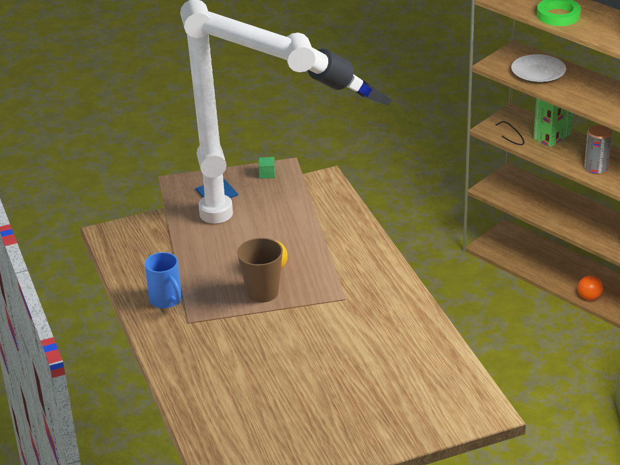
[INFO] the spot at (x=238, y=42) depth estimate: 2.92 meters.
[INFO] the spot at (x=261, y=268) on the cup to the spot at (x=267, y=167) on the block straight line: 0.45 meters.
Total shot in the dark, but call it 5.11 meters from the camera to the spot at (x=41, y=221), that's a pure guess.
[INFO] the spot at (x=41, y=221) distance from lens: 4.8 meters.
